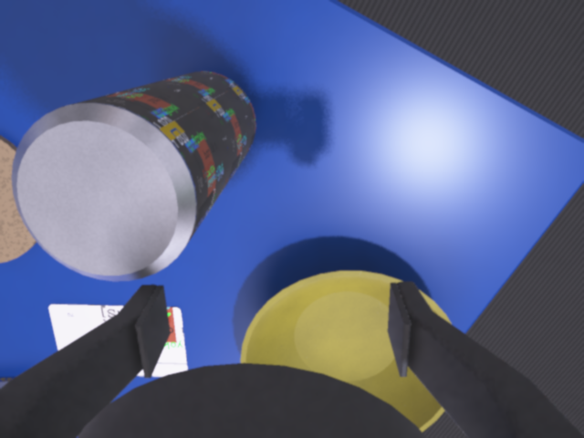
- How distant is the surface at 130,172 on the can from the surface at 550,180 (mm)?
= 223
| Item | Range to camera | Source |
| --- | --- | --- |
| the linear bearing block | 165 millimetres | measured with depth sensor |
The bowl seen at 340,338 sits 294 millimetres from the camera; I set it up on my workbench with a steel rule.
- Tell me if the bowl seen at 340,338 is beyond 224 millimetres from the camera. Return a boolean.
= true
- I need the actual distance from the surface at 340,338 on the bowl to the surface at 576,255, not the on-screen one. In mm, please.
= 1203
